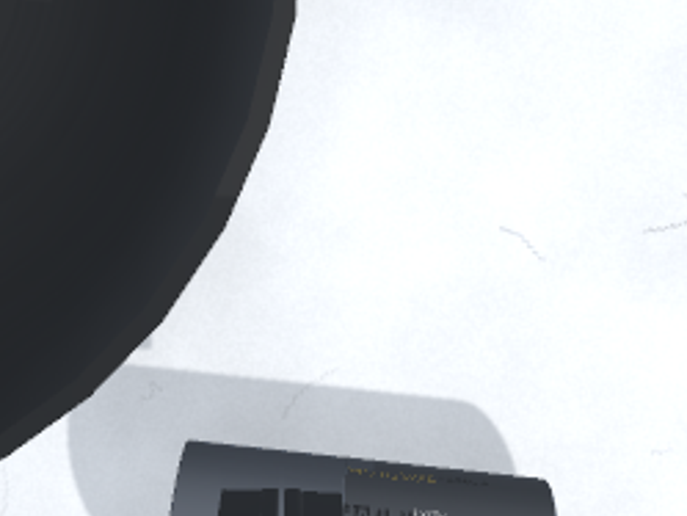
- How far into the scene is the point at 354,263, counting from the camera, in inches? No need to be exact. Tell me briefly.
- Depth: 8in.
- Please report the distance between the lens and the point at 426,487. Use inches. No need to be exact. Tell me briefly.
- Its depth is about 8in.
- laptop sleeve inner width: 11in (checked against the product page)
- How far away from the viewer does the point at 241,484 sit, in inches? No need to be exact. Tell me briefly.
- Maybe 8in.
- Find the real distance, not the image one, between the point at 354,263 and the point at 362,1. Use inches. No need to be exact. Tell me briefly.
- Just about 2in.
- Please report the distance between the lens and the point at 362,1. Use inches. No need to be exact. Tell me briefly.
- Around 8in.
